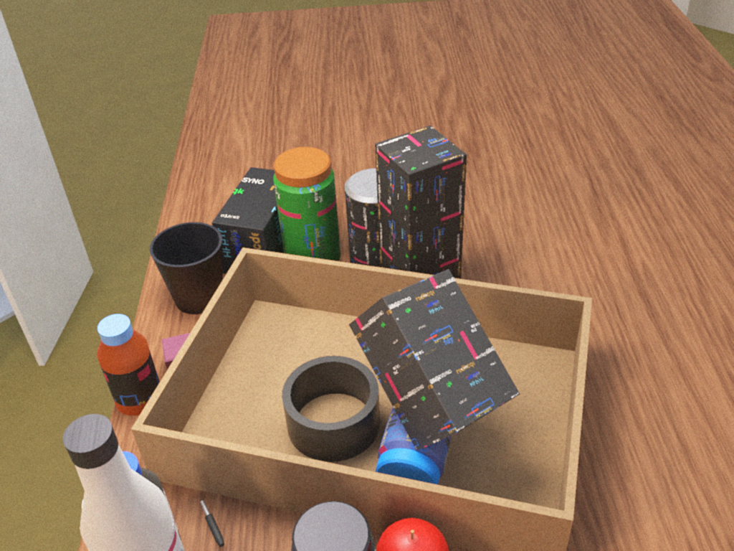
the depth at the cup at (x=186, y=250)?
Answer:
I'd say 92.1 centimetres.
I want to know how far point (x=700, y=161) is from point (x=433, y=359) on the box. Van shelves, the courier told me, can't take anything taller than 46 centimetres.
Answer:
approx 66.2 centimetres
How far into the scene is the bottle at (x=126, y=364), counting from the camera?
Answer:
The depth is 75.2 centimetres.
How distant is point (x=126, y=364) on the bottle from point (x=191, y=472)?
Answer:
~12.4 centimetres
